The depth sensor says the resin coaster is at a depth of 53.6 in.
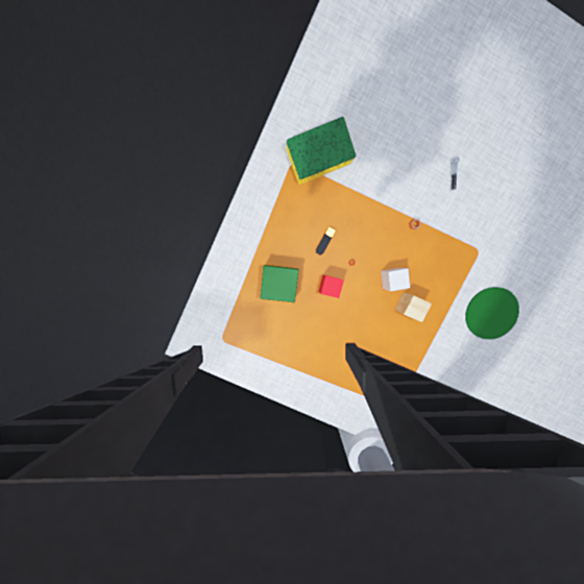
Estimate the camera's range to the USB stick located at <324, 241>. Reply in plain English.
It's roughly 15.1 in from the lens.
